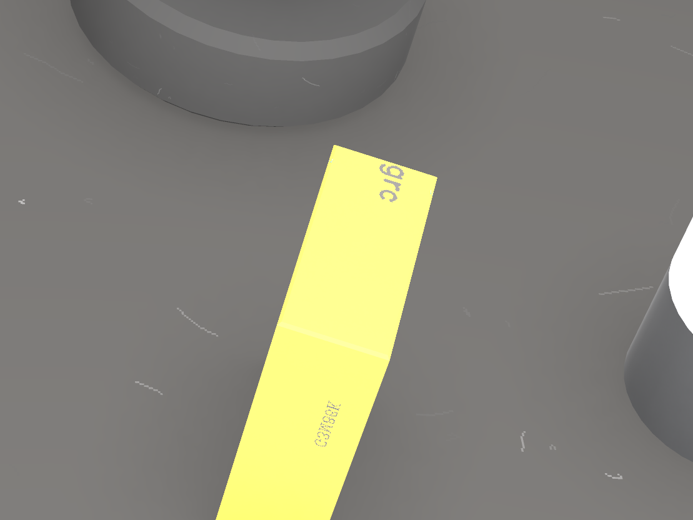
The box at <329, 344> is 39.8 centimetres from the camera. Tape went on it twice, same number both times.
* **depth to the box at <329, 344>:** 39.8 centimetres
